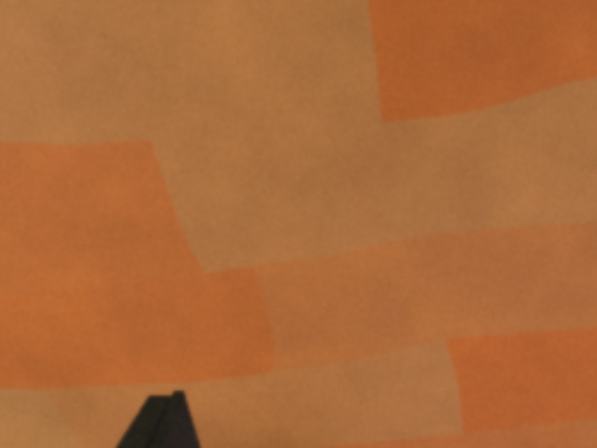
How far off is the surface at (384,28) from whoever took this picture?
around 158 millimeters

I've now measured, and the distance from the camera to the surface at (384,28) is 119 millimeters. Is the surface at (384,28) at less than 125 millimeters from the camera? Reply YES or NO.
YES

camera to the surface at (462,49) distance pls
around 119 millimeters

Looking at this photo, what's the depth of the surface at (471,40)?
around 117 millimeters

